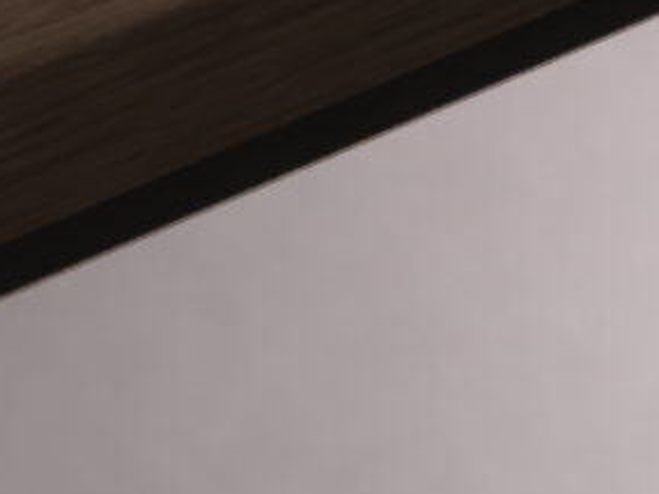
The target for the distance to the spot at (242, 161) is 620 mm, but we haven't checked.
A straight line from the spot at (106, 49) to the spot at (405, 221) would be 649 mm long.
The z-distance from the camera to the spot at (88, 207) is 1234 mm.
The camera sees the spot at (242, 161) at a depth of 1240 mm.
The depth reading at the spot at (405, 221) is 304 mm.
